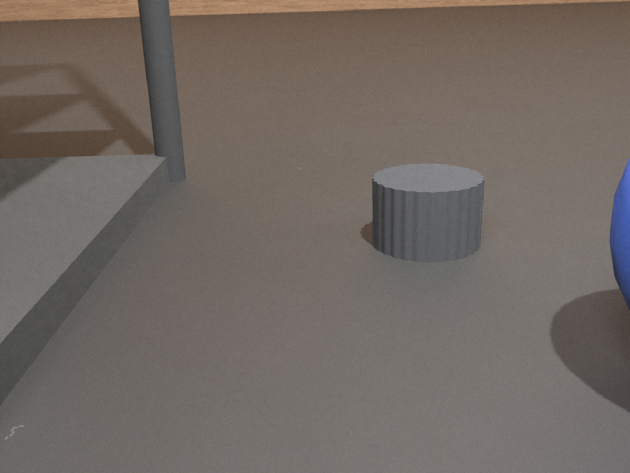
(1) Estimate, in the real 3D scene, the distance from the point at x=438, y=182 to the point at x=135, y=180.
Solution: 13.2cm or so.
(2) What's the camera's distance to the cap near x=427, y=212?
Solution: It's roughly 21.9cm from the lens.
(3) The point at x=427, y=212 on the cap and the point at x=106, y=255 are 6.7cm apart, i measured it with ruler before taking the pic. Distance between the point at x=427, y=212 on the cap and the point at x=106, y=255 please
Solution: From what you told me, 6.7cm.
